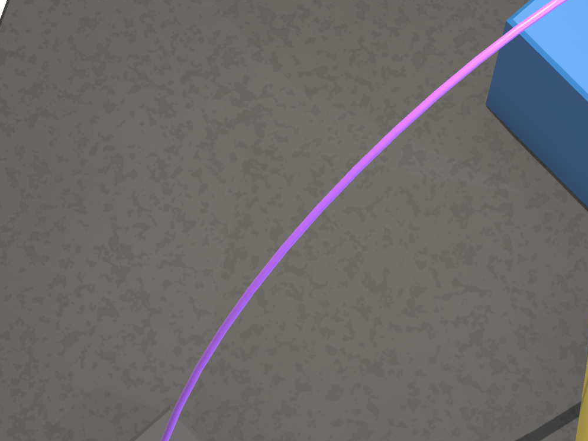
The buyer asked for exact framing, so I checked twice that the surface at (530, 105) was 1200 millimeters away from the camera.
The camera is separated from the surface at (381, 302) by 1228 millimeters.
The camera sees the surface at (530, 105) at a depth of 1200 millimeters.
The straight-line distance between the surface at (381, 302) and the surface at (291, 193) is 80 millimeters.
